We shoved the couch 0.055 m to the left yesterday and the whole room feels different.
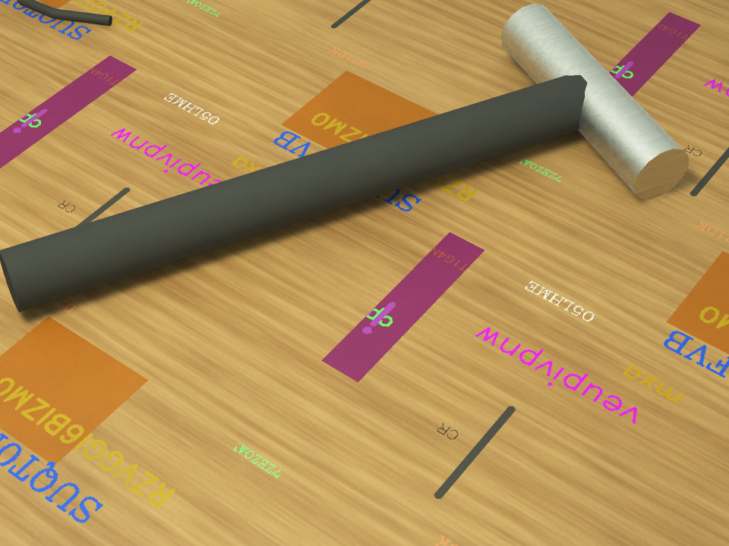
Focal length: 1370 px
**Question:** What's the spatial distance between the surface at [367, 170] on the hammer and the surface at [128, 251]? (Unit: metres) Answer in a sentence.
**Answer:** It's about 0.103 m.

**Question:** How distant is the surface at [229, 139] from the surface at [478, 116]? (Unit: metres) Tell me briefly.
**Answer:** Around 0.11 m.

